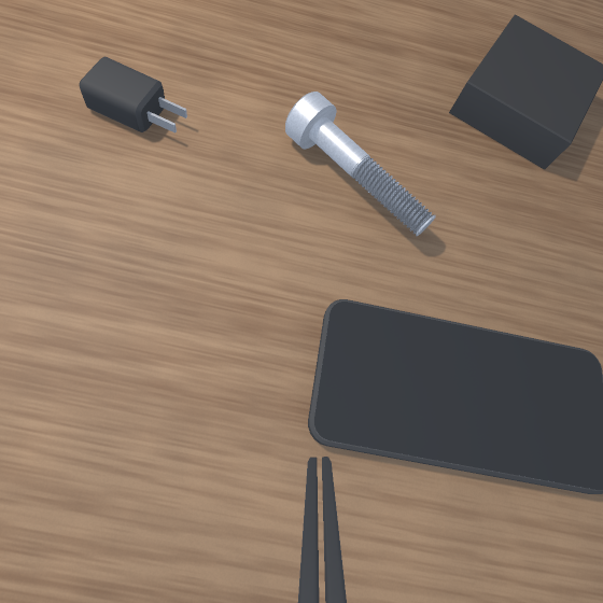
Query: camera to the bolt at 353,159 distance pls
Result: 25.6 centimeters
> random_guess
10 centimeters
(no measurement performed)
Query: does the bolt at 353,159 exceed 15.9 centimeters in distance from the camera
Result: yes
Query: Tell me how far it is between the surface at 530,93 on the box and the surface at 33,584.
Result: 37.2 centimeters
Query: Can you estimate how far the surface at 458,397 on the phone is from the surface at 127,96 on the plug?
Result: 24.1 centimeters
